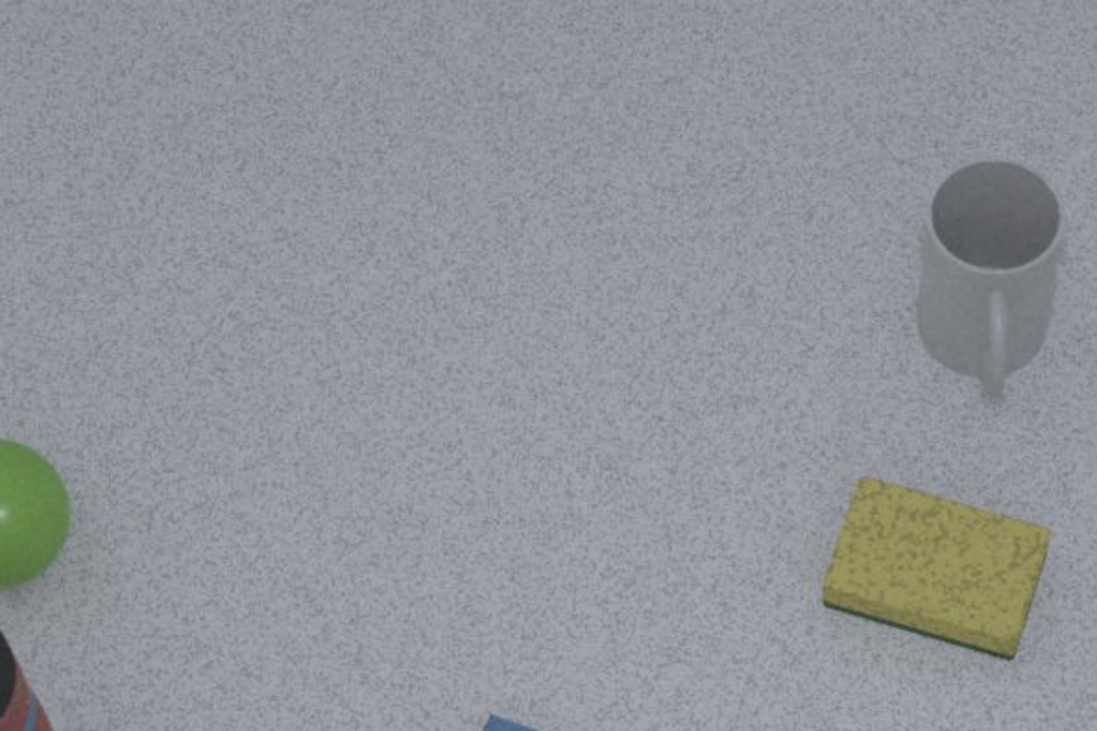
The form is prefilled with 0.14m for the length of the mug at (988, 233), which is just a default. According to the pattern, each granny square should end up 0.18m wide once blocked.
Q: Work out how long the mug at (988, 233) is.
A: 0.12m.
